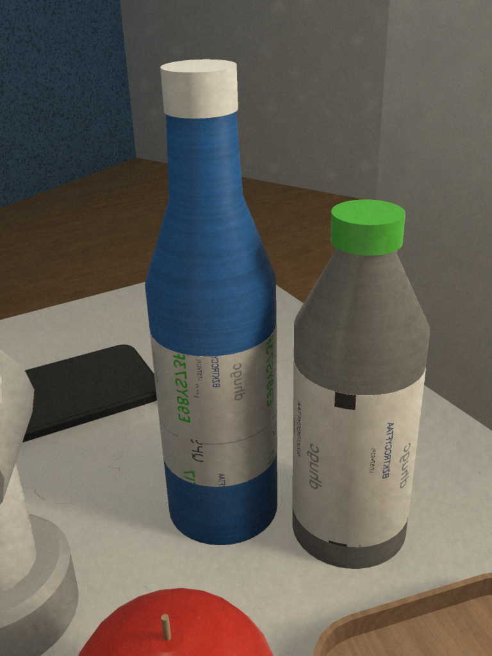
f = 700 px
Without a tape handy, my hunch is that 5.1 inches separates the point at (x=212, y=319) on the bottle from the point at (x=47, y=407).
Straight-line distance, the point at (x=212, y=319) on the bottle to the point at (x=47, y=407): 8.1 inches.
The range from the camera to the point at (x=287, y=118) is 132.4 inches.
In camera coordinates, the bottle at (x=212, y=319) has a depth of 11.8 inches.
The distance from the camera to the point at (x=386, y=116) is 28 inches.
